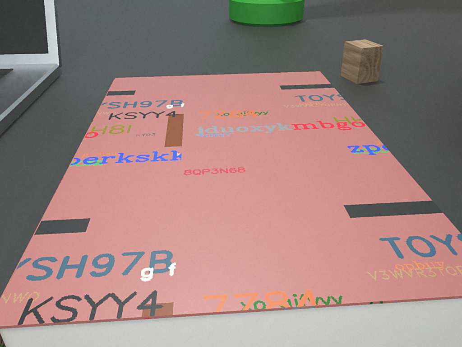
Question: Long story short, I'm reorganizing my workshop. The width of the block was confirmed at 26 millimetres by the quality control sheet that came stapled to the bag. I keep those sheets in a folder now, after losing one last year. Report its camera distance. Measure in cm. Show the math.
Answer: Physical span ≈ 2.6 cm (as stated)
Endpoints: (342, 59), (380, 64)
Span in pixels = √((380 − 342)² + (64 − 59)²) = 38 px
Focal length ≈ 420 px
Distance from the camera = focal length × physical span / span in pixels = 420 × 2.6 / 38 = 28.7 cm
